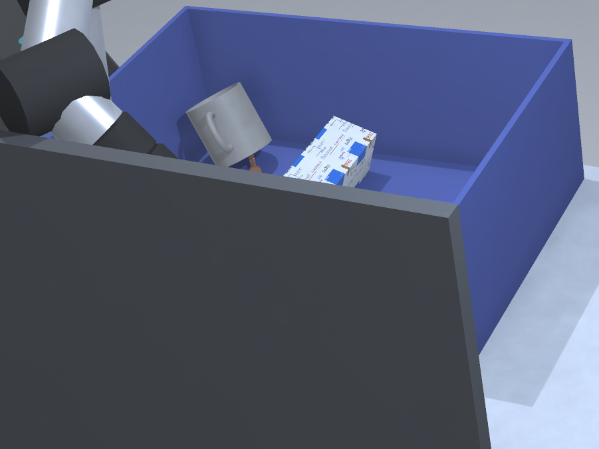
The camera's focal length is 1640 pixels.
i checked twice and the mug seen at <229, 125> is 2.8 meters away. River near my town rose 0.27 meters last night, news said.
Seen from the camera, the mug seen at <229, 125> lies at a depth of 2.8 meters.
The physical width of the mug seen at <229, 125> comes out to 0.1 meters.
